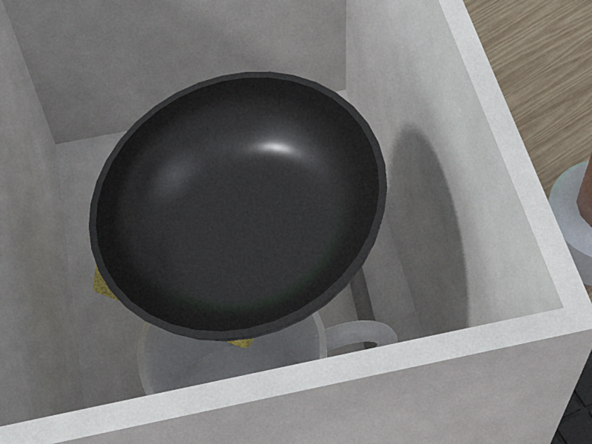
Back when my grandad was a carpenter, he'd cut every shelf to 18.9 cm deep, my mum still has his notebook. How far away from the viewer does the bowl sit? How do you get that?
Physical size ≈ 11.9 cm
Endpoints: (91, 250), (384, 163)
Size in the image = √((384 − 91)² + (250 − 163)²) = 306 px
Focal length ≈ 1050 px
Depth = focal length × physical size / size in the image = 1050 × 11.9 / 306 = 40.8 cm
